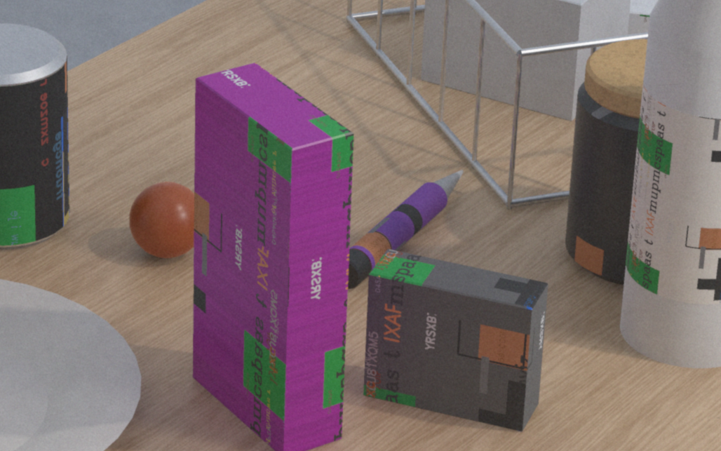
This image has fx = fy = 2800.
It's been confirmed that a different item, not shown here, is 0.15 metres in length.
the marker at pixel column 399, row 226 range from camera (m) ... 1.6
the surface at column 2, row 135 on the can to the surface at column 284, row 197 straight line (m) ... 0.3
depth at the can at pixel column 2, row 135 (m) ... 1.5
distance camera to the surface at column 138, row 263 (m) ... 1.6
